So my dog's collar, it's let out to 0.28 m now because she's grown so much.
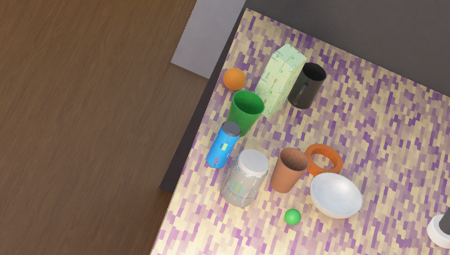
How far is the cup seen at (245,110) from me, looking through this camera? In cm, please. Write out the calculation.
Physical span ~ 8.0 cm
Edge pixels: (231, 102), (255, 121)
Apparent span = sqrt((255 - 231)**2 + (121 - 102)**2) = 31 px
Focal length ~ 1580 px
Depth = focal length * physical span / apparent span = 1580 * 8.0 / 31 = 407.7 cm
